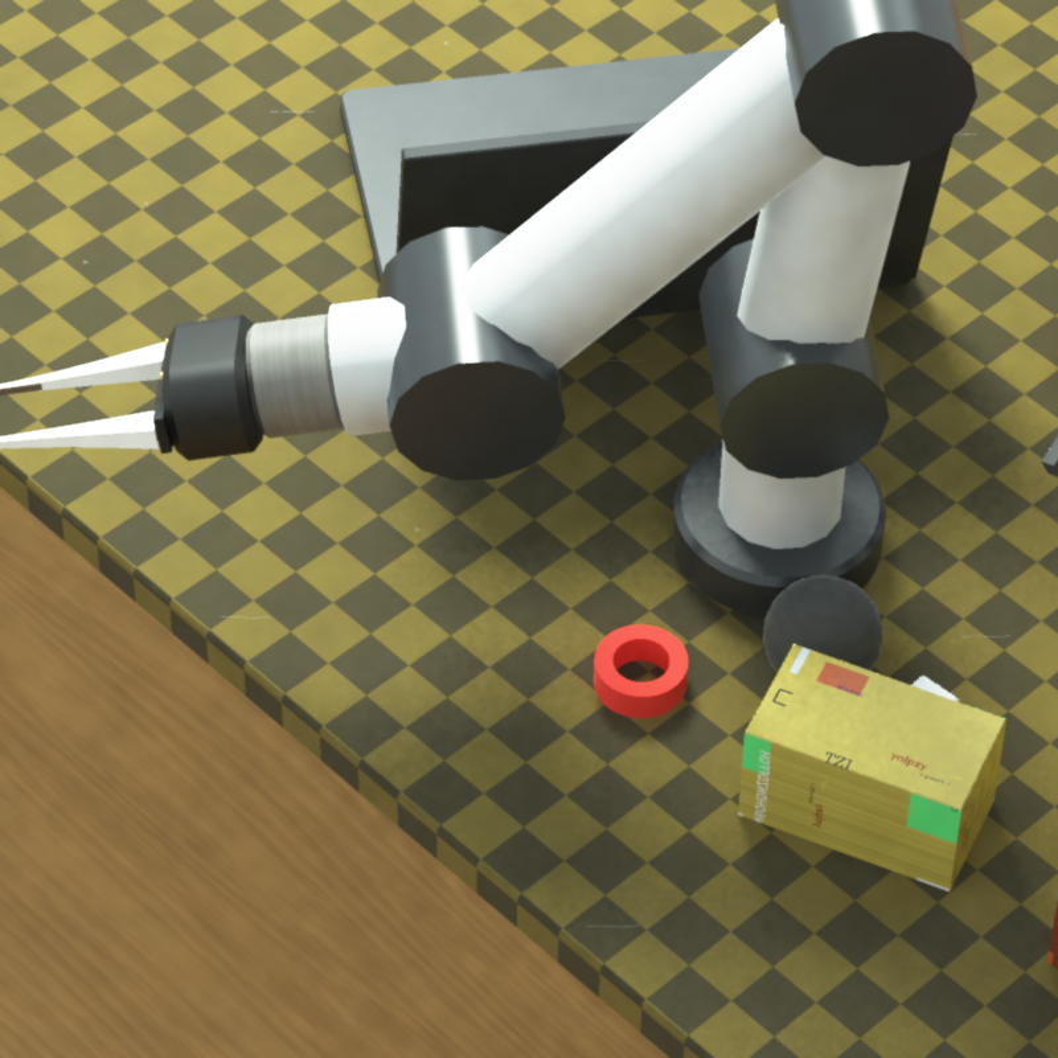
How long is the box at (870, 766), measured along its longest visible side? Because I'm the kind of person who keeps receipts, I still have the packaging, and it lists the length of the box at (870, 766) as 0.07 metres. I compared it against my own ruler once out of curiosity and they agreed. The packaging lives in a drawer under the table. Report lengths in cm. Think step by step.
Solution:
Actual size ≈ 7.0 cm (your figure)
No estimate is needed, so the answer is 7.0 cm.
